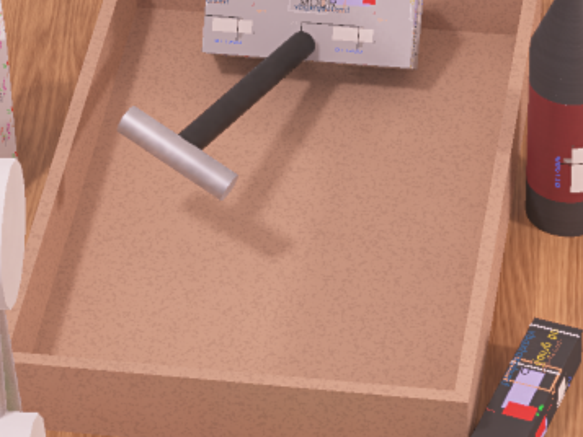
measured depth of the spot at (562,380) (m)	3.1
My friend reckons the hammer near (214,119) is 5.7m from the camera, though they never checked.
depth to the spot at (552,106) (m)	3.19
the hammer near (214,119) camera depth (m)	3.22
